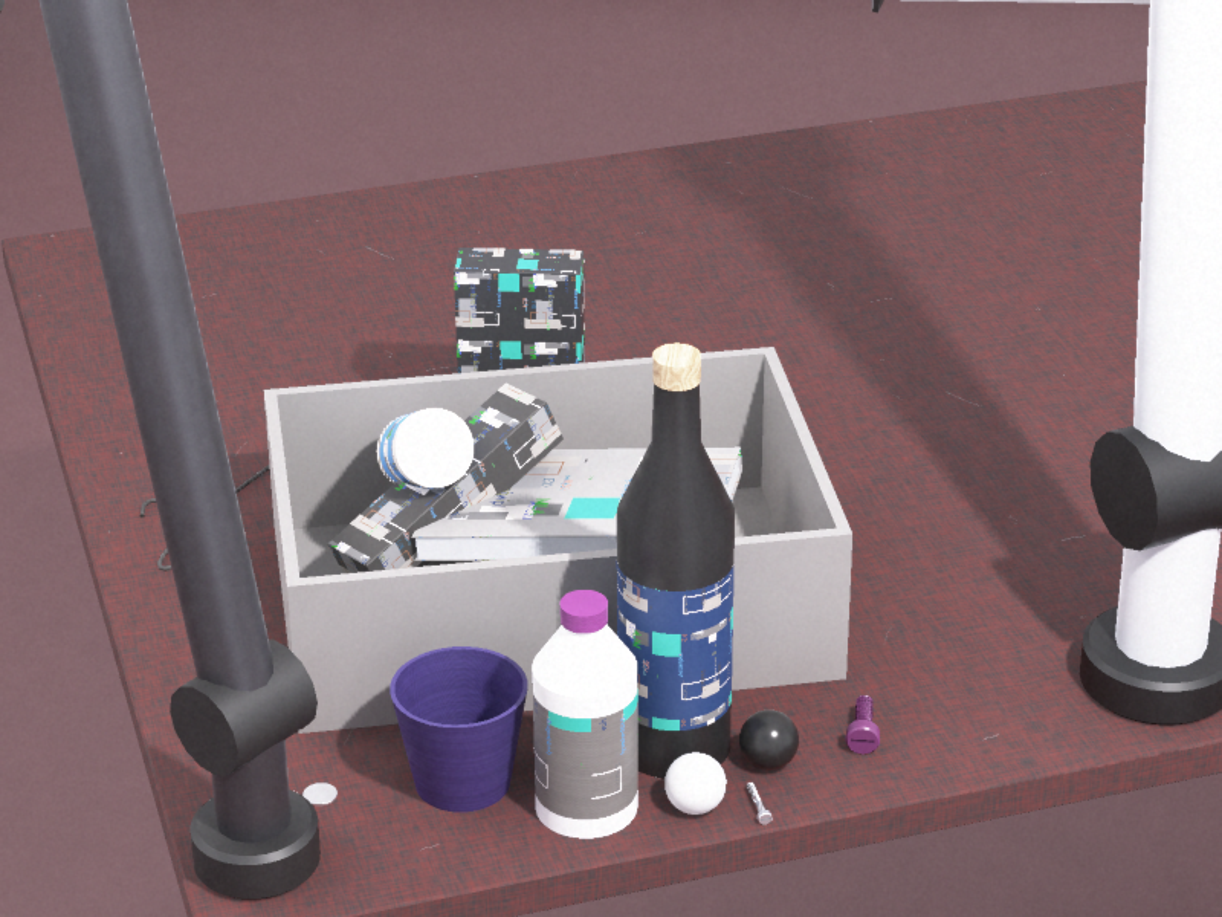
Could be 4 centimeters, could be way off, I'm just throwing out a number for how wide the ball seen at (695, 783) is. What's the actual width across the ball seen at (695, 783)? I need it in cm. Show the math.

Distance ≈ 190.9 cm
Edges: (665, 784), (724, 784)
Size in pixels = 724 - 665 = 59 px
Focal length ≈ 2960 px
True size = distance * size in pixels / focal length = 190.9 * 59 / 2960 = 3.8 cm
